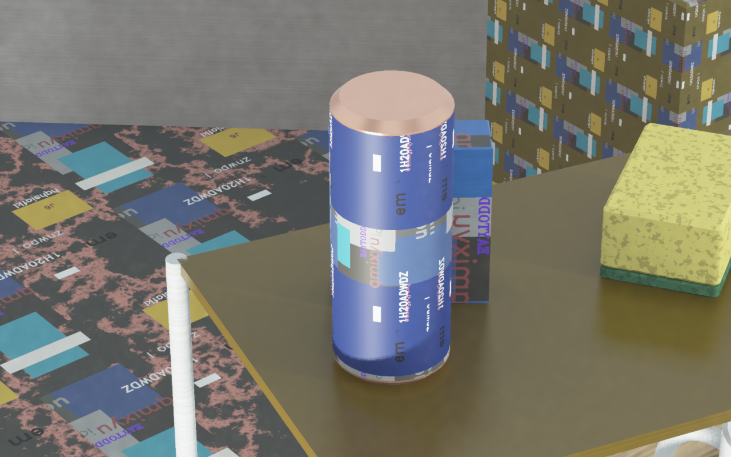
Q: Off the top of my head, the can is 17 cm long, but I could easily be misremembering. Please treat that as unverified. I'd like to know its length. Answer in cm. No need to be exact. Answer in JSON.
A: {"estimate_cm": 14}
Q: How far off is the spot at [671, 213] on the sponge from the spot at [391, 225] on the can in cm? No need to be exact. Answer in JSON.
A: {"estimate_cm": 16}
